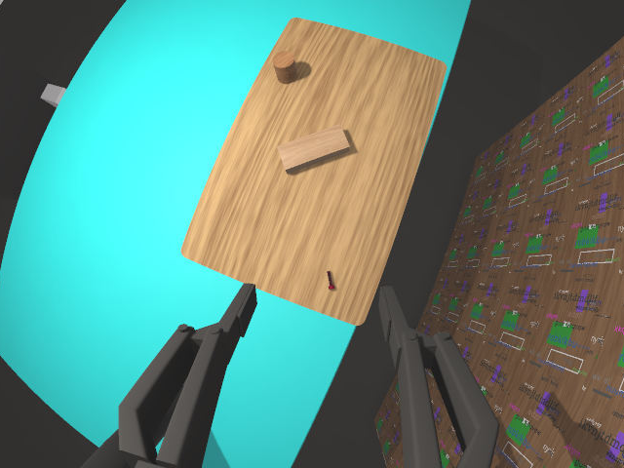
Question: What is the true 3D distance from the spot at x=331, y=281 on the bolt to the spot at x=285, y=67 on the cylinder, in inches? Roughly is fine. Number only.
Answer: 13

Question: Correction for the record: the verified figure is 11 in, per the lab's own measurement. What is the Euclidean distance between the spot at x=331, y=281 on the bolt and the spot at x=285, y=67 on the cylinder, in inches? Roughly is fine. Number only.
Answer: 11

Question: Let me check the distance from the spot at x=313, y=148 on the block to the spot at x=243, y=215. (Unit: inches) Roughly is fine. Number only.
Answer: 5

